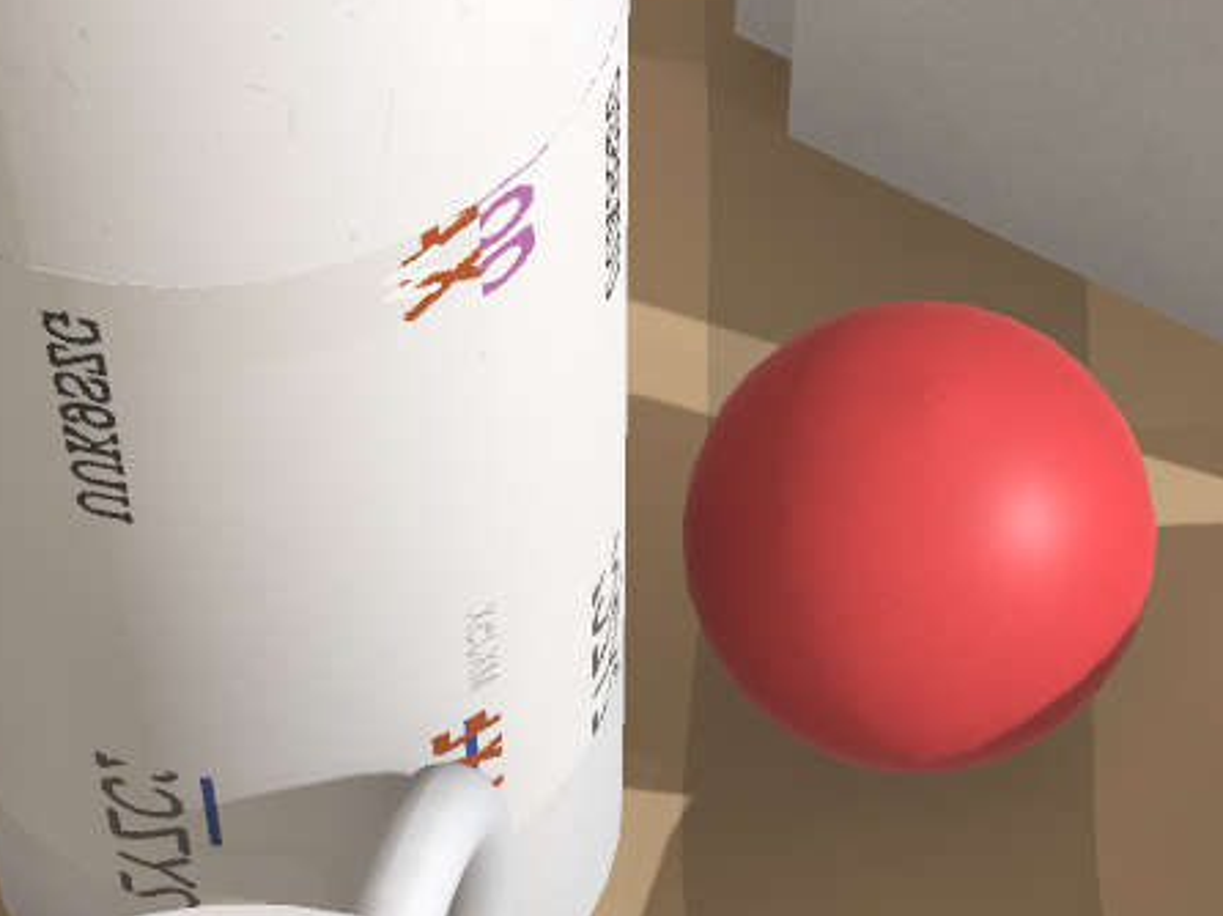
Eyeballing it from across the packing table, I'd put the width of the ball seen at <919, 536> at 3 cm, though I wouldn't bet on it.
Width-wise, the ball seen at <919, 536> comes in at 6 cm.
